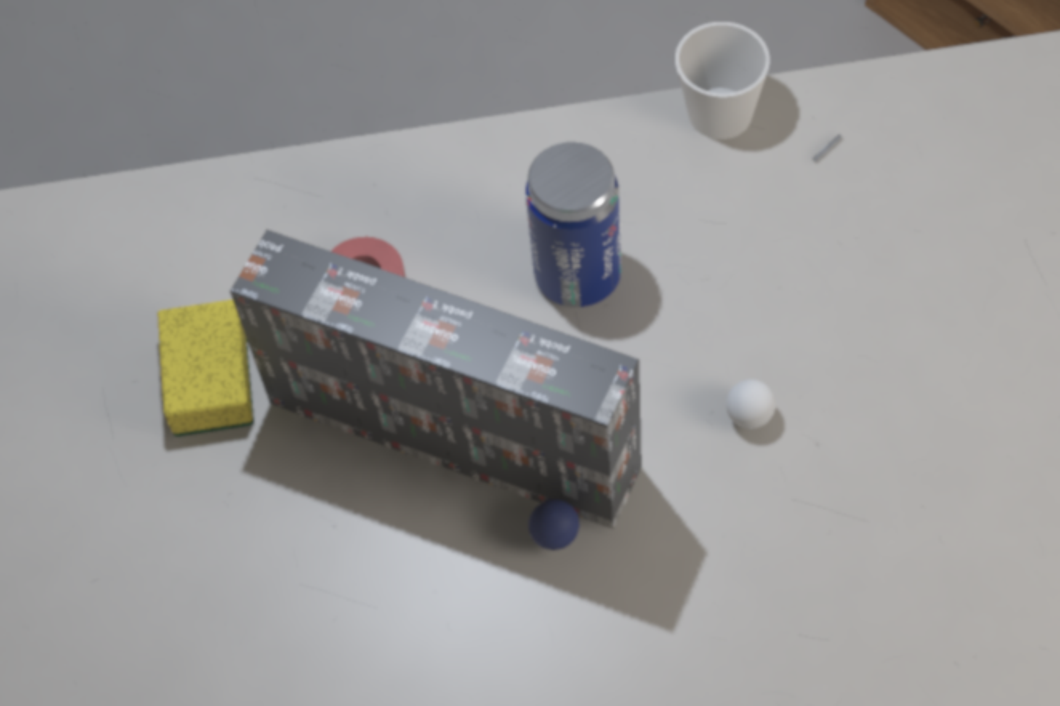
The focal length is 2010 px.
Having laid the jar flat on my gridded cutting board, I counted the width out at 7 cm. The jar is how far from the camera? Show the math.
True size = 7.0 cm (as stated)
Edges: (528, 226), (618, 223)
Apparent size = √((618 − 528)² + (226 − 223)²) = 90 px
Depth = focal length × true size / apparent size = 2010 × 7.0 / 90 = 156.3 cm
